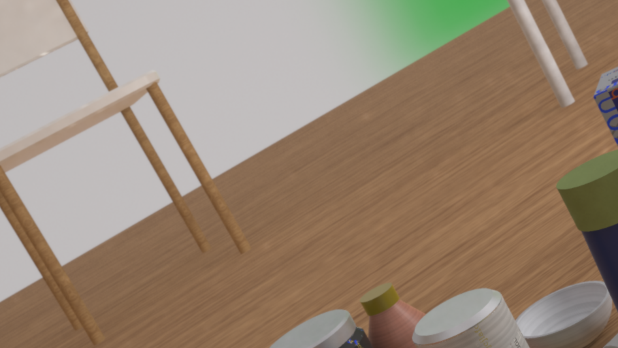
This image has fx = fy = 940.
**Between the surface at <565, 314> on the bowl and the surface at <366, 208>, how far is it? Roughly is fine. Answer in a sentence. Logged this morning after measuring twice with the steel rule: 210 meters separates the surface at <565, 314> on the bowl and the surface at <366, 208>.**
About 1.06 meters, going by the photo. Is 210 meters a typo?

